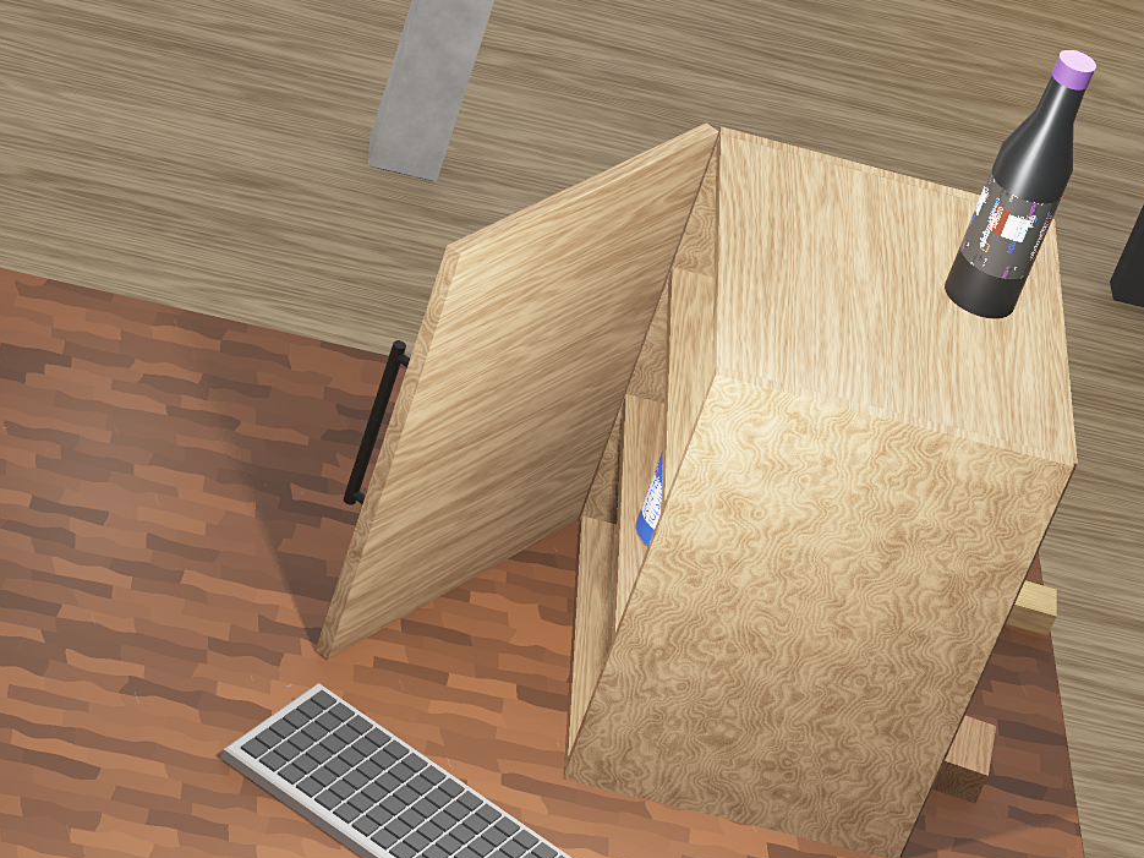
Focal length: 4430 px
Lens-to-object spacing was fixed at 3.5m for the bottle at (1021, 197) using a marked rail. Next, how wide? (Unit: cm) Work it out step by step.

Depth ≈ 350.0 cm (given)
Endpoints: (993, 169), (1061, 197)
Span in the image = √((1061 - 993)² + (197 - 169)²) = 74 px
Real span = depth · span in the image / focal length = 350.0 · 74 / 4430 = 5.8 cm
